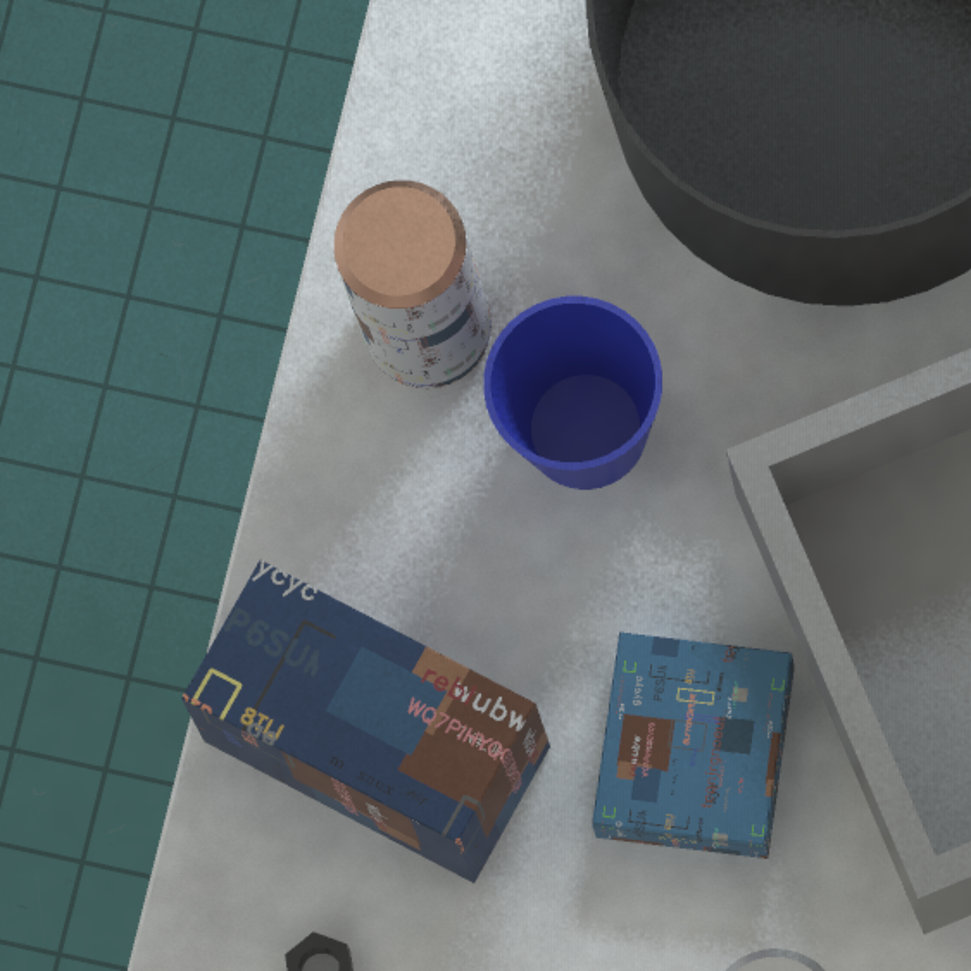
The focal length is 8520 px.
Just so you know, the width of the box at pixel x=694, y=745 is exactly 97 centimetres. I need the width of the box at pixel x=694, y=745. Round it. About 7 centimetres, going by the photo. Is 97 centimetres a typo?
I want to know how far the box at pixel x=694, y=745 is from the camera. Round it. Maybe 345 centimetres.
